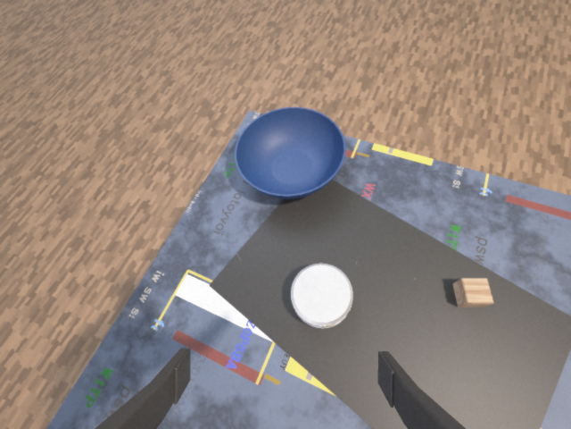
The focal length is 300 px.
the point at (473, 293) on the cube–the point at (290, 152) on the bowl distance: 36 centimeters.
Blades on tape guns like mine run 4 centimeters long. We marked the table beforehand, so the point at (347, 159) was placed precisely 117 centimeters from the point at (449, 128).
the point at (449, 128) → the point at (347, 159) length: 117 centimeters.
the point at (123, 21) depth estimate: 214 centimeters.
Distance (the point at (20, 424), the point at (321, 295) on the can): 133 centimeters.
